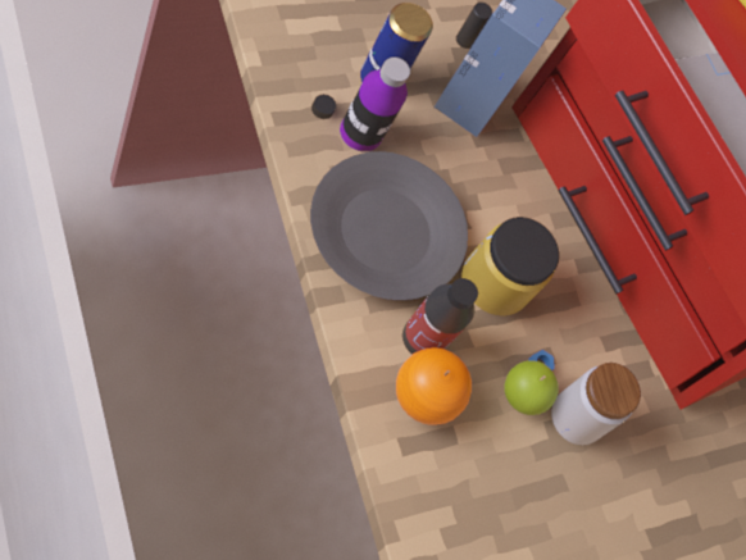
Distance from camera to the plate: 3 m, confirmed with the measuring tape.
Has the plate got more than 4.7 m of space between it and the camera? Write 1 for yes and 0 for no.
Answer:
0
